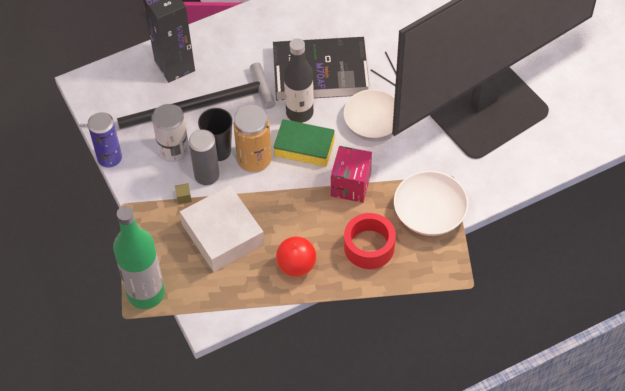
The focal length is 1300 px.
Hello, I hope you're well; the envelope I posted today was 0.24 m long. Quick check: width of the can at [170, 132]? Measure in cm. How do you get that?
Distance ~ 267.7 cm
Edges: (154, 135), (186, 129)
Apparent size = sqrt((186 - 154)**2 + (135 - 129)**2) = 33 px
Physical size = distance * apparent size / focal length = 267.7 * 33 / 1300 = 6.8 cm
